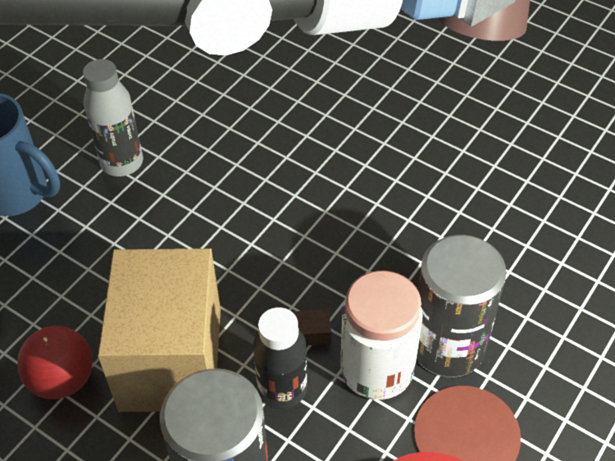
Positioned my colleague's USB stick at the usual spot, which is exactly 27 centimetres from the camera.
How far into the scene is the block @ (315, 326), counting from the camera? 83.9 centimetres
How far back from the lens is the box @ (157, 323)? 75.4 centimetres
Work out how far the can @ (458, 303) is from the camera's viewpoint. 73.5 centimetres
